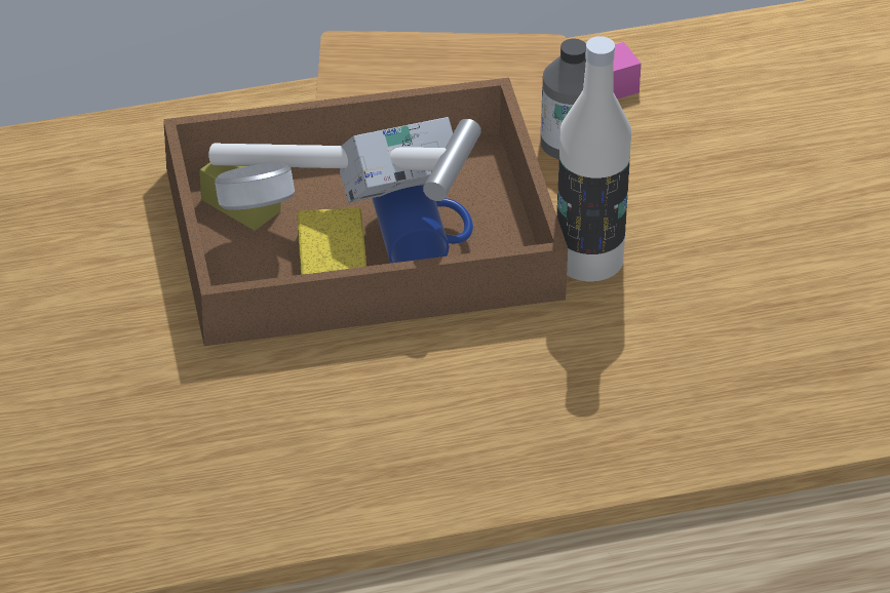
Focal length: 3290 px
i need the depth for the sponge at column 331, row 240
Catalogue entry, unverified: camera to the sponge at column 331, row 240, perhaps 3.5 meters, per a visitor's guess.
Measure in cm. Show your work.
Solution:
Actual size ≈ 7.1 cm
Endpoints: (299, 242), (363, 238)
Size in pixels = sqrt((363 - 299)^2 + (242 - 238)^2) = 64 px
Depth = focal length * actual size / size in pixels = 3290 * 7.1 / 64 = 365.0 cm
